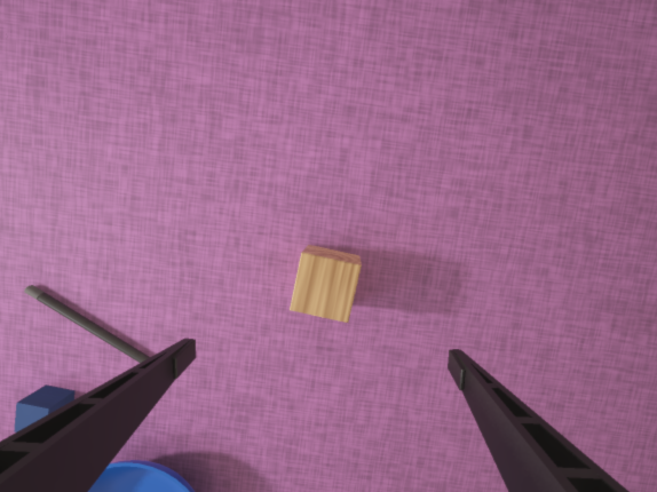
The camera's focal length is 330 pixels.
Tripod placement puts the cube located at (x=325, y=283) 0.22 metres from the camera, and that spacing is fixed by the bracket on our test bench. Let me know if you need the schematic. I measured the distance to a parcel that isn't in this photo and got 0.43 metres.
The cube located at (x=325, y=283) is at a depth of 0.22 metres.
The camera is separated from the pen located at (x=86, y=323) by 0.271 metres.
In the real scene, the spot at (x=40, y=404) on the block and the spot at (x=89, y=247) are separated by 0.124 metres, point to point.
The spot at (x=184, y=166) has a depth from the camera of 0.256 metres.
